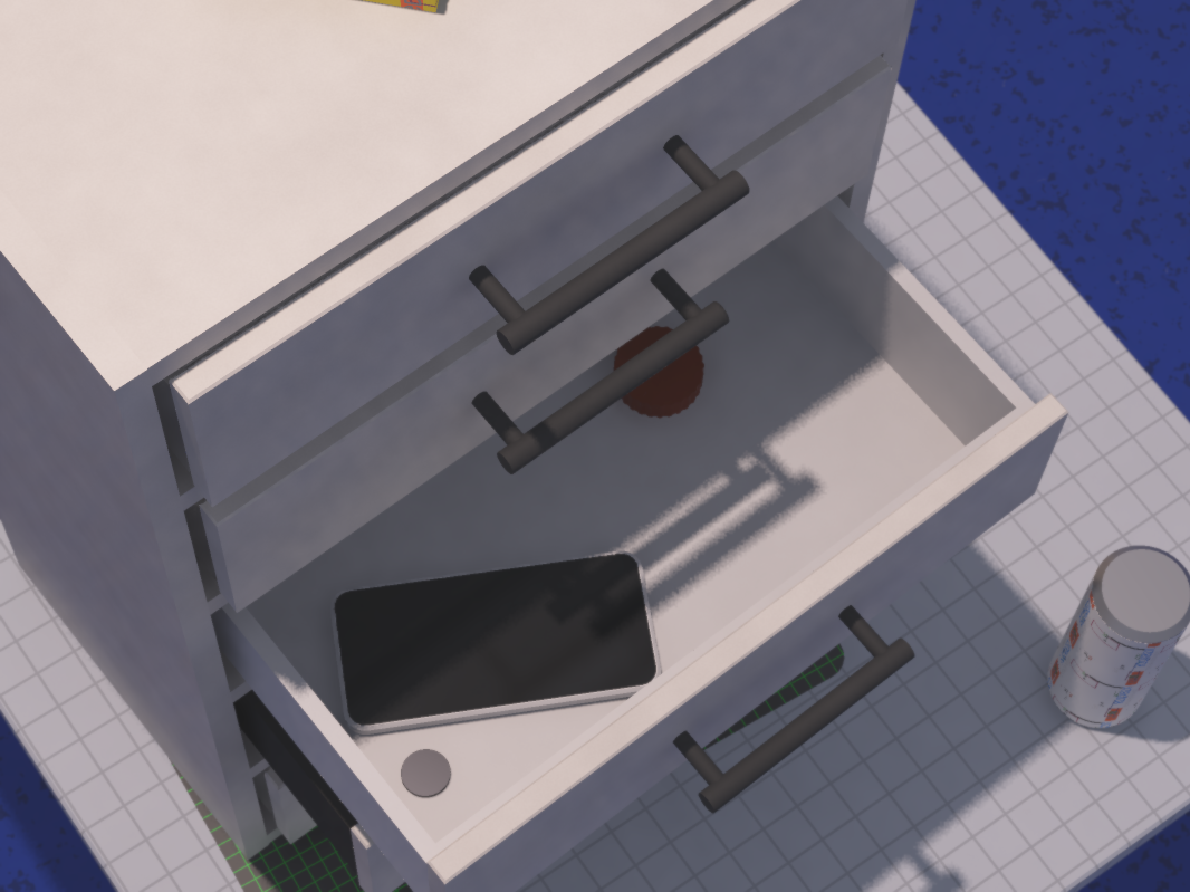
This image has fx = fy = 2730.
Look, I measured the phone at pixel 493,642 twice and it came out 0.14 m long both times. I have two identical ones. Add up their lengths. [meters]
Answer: 0.28
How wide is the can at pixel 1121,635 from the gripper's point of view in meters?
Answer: 0.05
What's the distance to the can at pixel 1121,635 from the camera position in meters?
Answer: 1.35
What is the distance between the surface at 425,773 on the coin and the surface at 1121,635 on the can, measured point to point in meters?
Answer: 0.37
